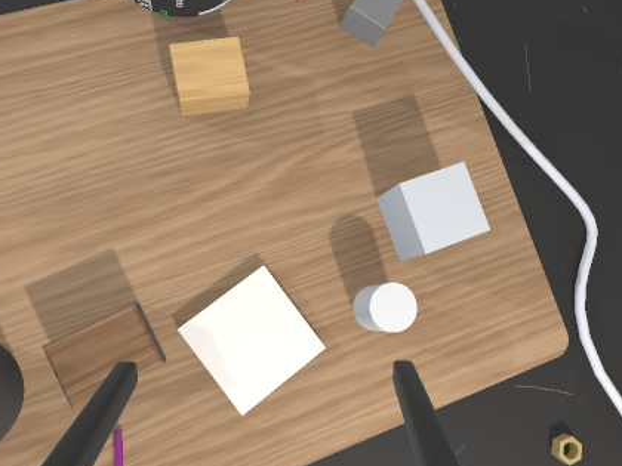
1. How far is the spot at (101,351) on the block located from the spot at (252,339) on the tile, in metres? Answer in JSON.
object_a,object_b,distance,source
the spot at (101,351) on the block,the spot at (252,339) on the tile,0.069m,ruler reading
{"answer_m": 0.069}
